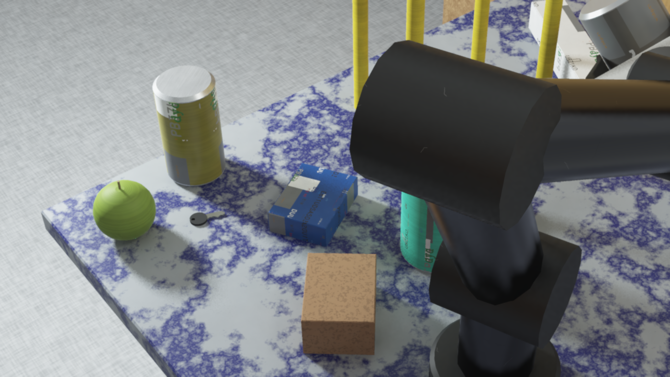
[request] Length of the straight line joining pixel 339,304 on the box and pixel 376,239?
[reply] 14 cm
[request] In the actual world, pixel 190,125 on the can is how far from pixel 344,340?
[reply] 30 cm
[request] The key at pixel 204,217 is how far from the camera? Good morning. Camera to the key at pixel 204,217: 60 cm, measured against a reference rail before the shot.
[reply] 60 cm
